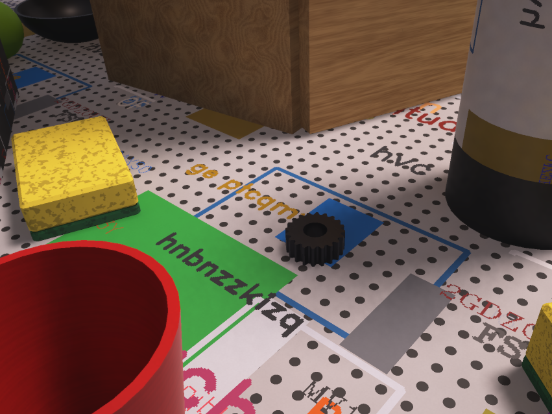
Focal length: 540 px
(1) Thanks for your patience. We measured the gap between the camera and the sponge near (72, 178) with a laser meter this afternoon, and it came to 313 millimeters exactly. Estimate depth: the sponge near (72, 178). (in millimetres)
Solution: 313 millimeters.
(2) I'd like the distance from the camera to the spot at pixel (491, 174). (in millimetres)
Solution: ~275 millimeters.
